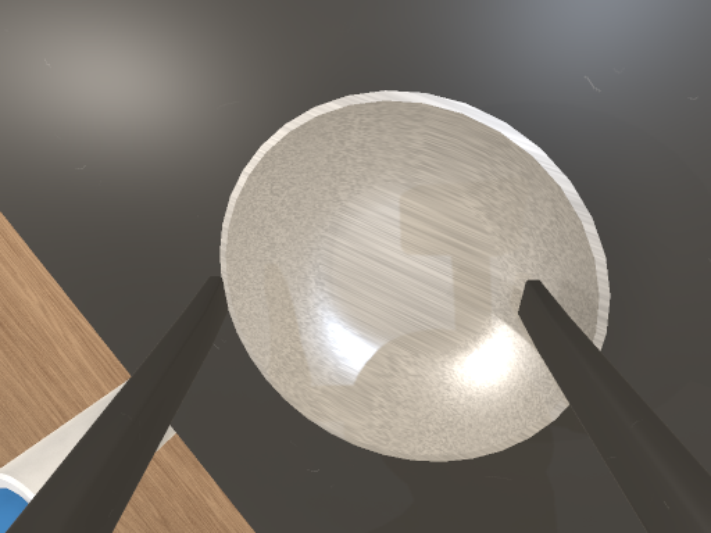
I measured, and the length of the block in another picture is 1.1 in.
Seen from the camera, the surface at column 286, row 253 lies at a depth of 7.7 in.
